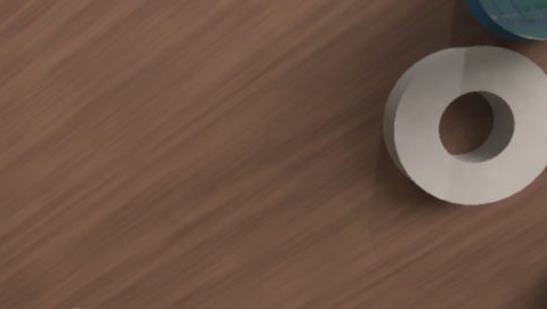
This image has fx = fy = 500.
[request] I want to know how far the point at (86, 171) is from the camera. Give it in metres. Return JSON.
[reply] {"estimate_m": 0.248}
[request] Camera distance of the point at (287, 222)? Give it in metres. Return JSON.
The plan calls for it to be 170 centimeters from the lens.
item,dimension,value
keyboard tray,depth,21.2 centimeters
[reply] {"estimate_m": 0.258}
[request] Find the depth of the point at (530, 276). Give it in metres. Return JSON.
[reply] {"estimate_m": 0.269}
